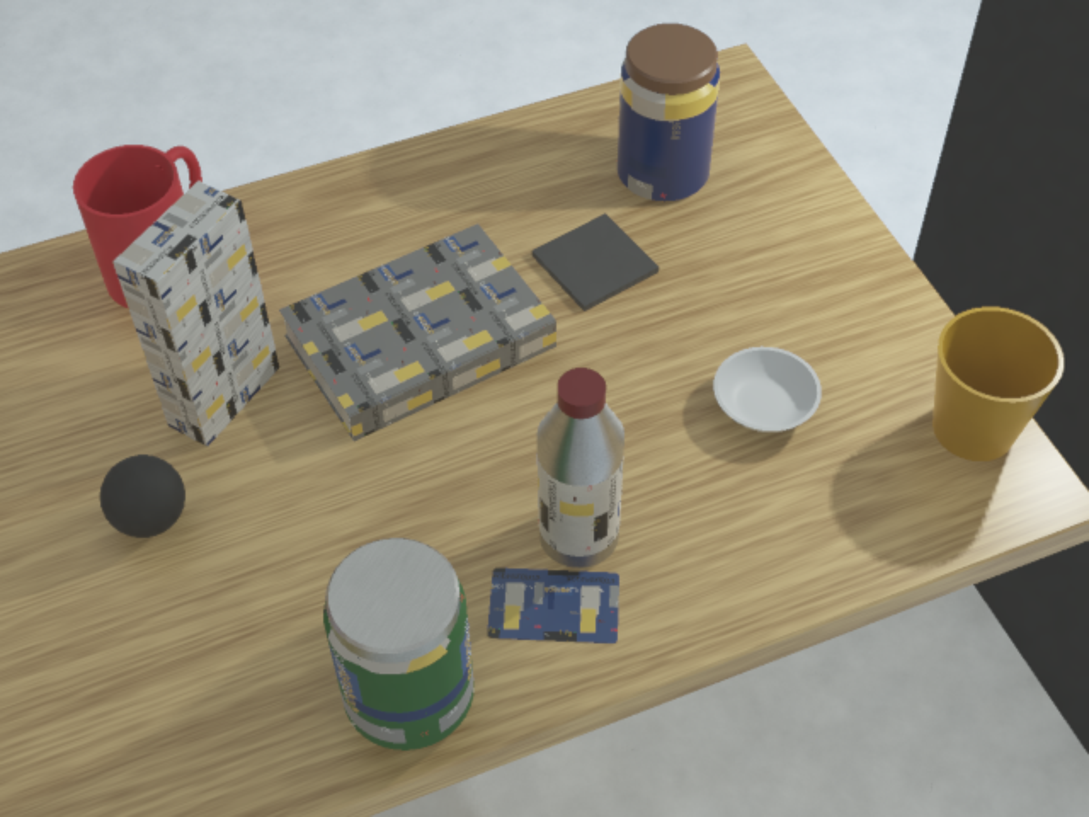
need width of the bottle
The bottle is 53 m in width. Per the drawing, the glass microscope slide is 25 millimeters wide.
Roughly 53 millimeters. The 53 m figure must have the wrong number or unit.
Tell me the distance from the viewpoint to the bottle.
Looks like 953 millimeters.
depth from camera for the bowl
It's about 1130 millimeters away.
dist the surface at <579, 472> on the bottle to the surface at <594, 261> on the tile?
Looks like 297 millimeters.
